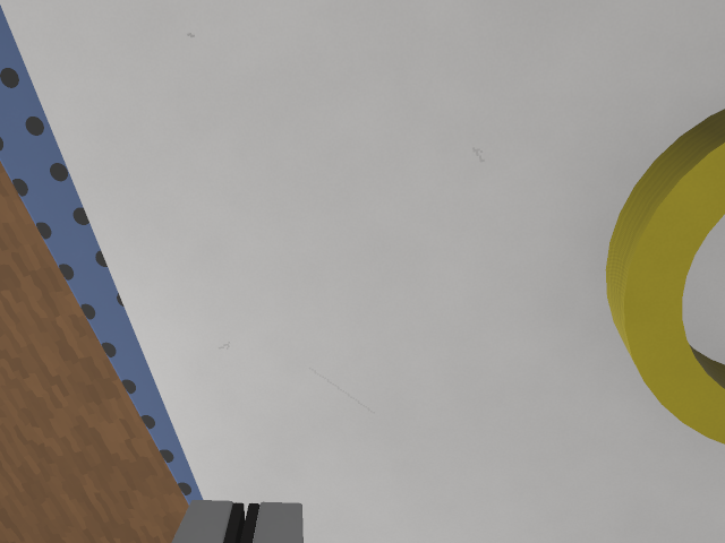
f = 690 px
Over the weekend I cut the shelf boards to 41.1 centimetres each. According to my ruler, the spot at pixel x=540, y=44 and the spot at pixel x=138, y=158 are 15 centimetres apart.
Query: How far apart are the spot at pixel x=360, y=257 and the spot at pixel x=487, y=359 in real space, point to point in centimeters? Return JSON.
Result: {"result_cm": 6.5}
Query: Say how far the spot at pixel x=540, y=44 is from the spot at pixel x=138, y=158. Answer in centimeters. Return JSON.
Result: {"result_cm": 15}
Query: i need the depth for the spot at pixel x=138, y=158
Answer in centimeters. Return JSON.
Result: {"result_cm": 25.9}
